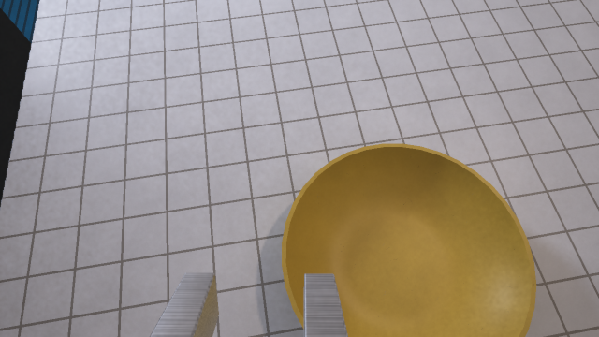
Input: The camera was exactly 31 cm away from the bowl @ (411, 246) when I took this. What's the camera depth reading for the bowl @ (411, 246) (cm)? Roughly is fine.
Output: 31 cm from the camera.
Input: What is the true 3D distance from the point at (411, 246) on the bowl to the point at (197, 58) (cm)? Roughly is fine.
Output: I get 29 cm.
